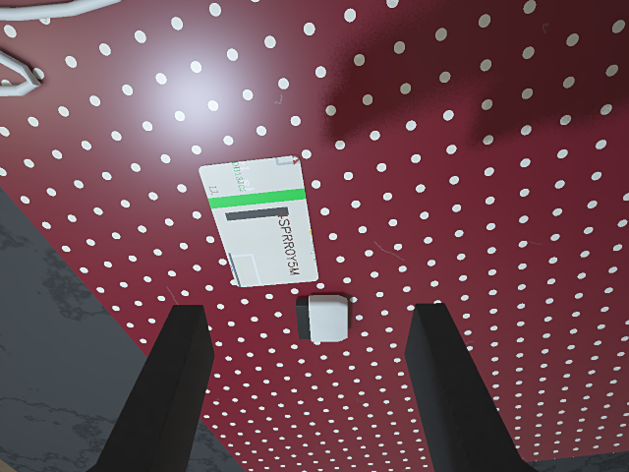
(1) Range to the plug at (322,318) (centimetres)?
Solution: 24.4 centimeters.
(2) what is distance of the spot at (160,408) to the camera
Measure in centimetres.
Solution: 7.5 centimeters.
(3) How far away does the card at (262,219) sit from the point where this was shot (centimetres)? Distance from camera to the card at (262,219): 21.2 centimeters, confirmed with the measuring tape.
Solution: 21.2 centimeters.
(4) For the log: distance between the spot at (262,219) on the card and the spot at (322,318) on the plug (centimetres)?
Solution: 7.9 centimeters.
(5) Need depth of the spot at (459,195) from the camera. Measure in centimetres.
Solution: 20.2 centimeters.
